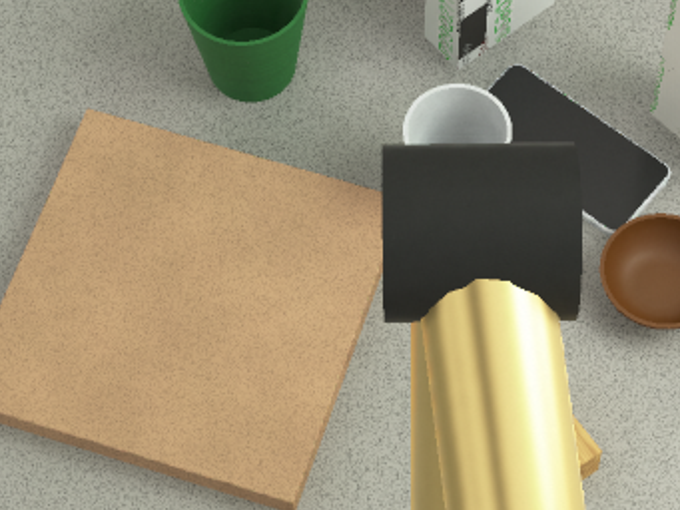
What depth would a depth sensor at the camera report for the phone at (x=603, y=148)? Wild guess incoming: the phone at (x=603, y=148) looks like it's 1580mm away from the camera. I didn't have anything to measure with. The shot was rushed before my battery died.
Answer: 1584mm
